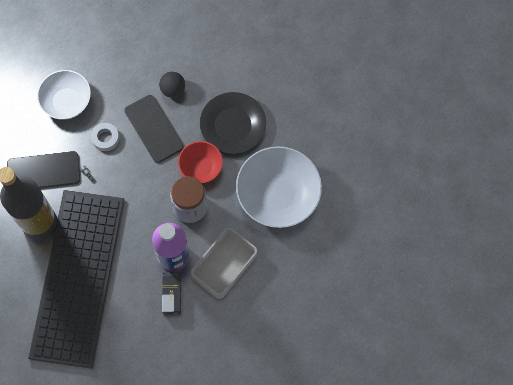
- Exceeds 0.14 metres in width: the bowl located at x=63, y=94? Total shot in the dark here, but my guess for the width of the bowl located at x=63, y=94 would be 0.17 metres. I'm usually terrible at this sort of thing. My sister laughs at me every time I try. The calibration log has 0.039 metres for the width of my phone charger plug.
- No
